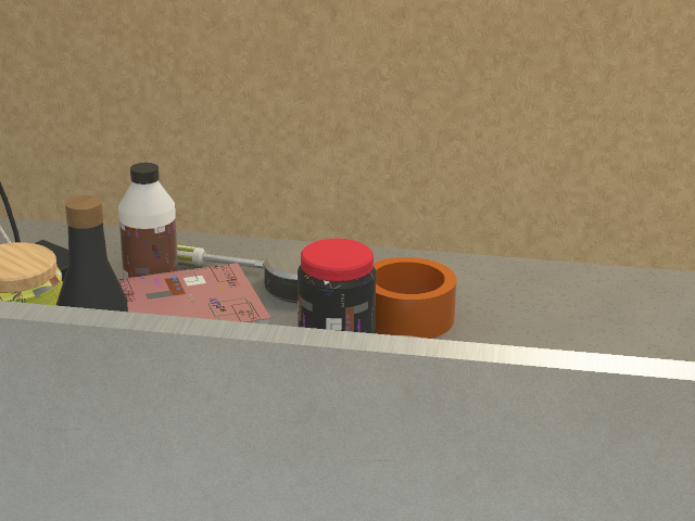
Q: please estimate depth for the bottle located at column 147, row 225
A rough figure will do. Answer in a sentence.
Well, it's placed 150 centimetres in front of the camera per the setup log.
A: The camera sees the bottle located at column 147, row 225 at a depth of 150 centimetres.
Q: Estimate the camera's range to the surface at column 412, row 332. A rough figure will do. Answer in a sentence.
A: Measured from the camera, the surface at column 412, row 332 is 145 centimetres away.
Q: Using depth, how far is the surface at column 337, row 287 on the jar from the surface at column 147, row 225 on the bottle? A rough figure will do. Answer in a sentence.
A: The distance from the surface at column 337, row 287 on the jar to the surface at column 147, row 225 on the bottle is 27 centimetres.
